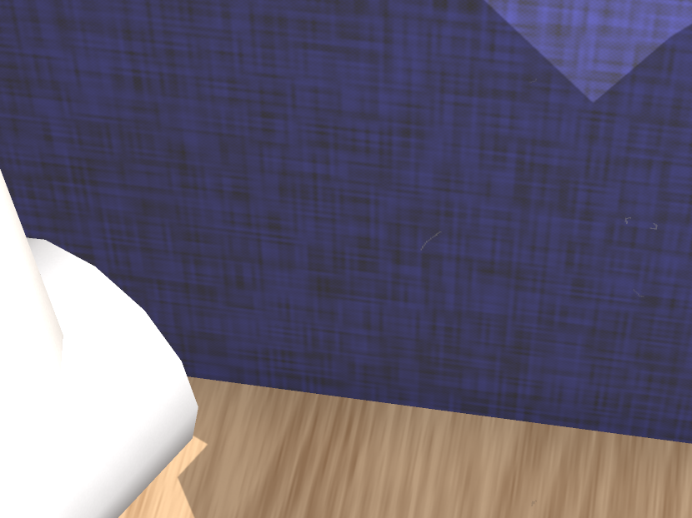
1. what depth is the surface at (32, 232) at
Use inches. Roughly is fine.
33
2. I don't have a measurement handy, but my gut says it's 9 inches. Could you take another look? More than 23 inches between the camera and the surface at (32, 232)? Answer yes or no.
Yes.
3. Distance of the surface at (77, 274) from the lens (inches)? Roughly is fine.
25
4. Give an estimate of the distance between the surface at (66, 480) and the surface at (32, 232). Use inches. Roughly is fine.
10
